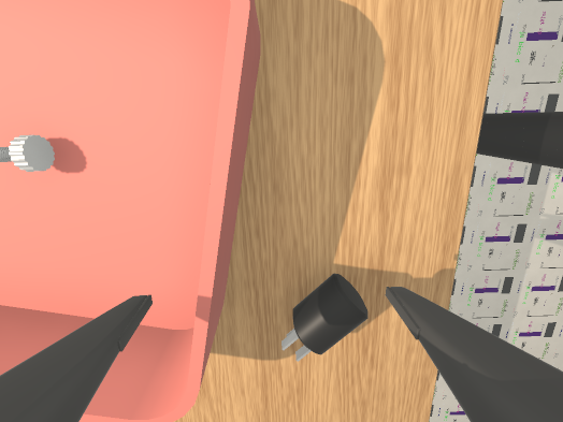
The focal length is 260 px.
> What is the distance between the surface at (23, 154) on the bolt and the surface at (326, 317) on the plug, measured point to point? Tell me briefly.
Somewhere around 18 centimetres.
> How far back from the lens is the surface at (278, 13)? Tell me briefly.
Looks like 12.8 centimetres.
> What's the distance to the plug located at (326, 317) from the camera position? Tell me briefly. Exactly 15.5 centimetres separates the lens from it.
Based on your figure, 15.5 centimetres.
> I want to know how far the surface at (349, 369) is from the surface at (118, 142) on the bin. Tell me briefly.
22.3 centimetres
